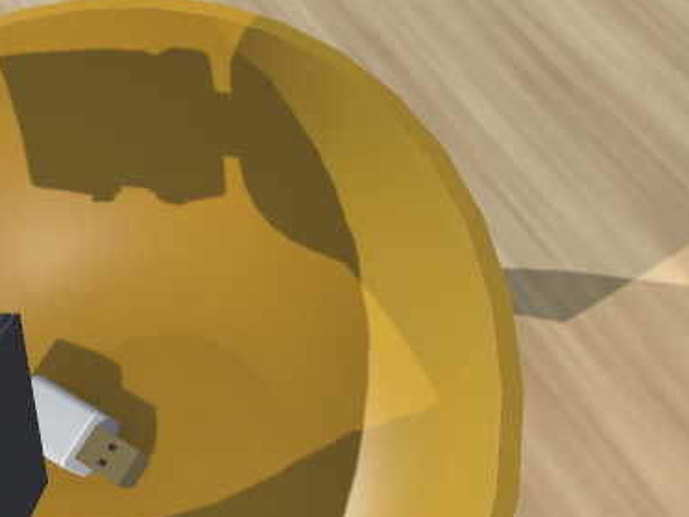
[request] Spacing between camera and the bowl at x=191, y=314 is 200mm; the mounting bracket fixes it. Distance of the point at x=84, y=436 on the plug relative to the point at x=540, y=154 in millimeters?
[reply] 120mm
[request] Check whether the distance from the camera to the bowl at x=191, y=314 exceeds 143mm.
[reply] yep
